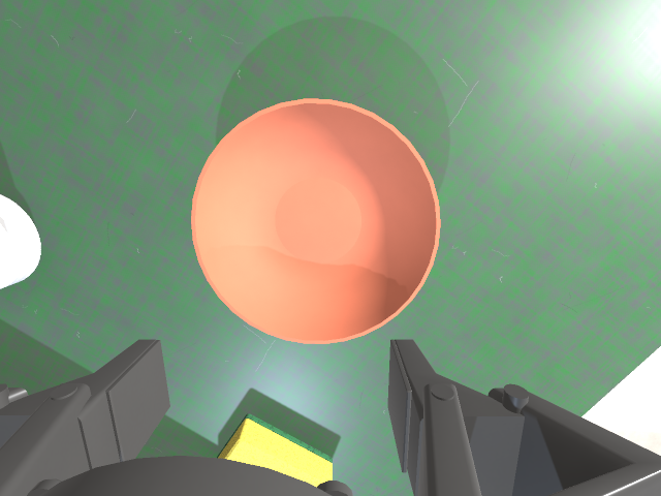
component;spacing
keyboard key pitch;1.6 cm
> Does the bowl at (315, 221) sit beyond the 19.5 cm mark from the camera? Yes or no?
yes
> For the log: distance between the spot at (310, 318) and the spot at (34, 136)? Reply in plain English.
Straight-line distance, the spot at (310, 318) to the spot at (34, 136): 28.5 cm.
